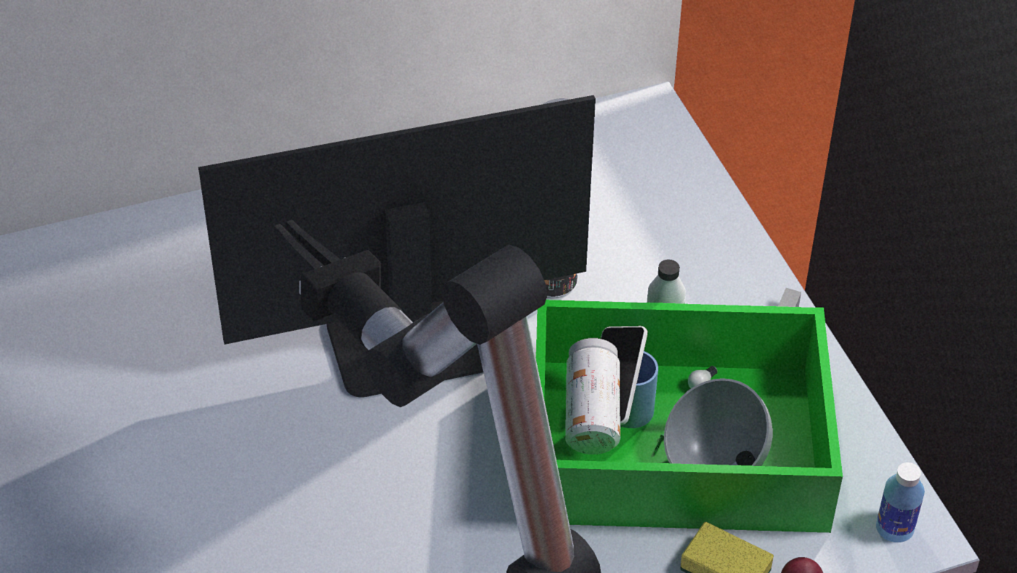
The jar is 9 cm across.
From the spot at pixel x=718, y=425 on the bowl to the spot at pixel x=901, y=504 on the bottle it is 36 cm.
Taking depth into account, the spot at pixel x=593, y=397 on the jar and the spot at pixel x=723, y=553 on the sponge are 34 cm apart.
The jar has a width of 9 cm.
